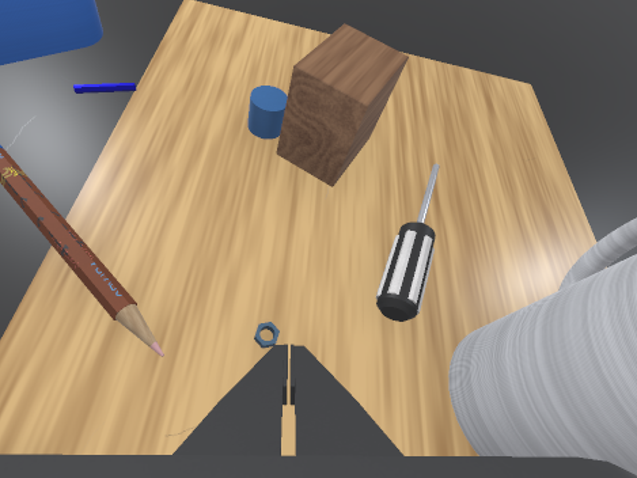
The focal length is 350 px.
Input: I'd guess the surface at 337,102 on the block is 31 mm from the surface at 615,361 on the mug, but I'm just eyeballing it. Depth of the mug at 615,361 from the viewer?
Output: 98 mm
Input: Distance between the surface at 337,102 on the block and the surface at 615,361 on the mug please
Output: 137 mm
